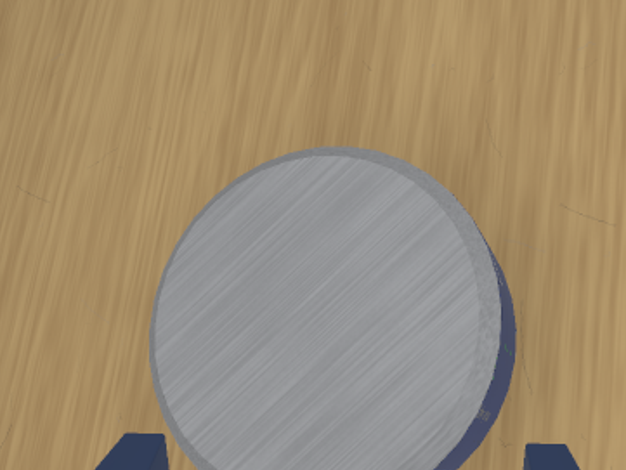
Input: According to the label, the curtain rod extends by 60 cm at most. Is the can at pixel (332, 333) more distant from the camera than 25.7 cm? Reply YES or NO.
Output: NO
